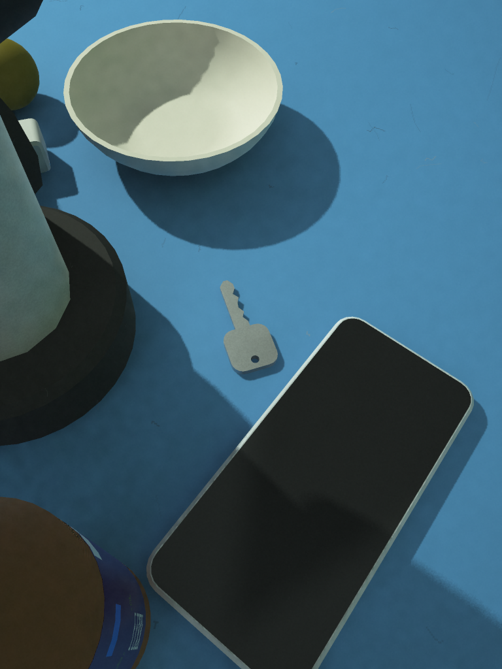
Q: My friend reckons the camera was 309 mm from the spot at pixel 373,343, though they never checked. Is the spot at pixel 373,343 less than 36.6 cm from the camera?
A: yes
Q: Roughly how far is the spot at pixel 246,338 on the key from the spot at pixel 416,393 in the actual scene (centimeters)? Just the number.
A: 8.3
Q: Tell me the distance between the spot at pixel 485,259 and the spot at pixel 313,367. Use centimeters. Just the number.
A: 12.2
